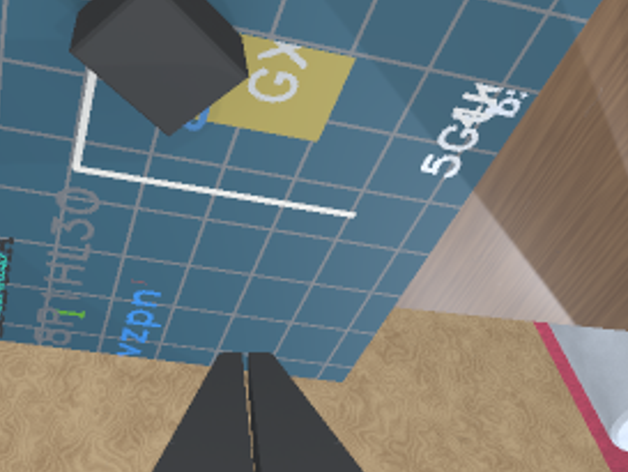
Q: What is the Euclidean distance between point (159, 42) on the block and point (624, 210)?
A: 0.261 meters.
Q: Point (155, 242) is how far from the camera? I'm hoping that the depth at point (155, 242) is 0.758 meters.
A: 0.335 meters.
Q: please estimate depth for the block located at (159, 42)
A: 0.219 meters.
